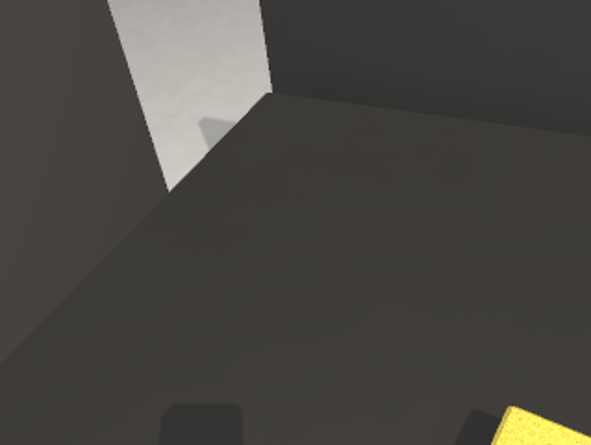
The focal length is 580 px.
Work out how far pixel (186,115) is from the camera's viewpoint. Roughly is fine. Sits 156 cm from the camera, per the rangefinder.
You said it's 156 cm.
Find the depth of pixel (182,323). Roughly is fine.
29 cm.
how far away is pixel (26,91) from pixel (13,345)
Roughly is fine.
Straight line: 20 cm.
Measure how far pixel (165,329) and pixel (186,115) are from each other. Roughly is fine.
133 cm
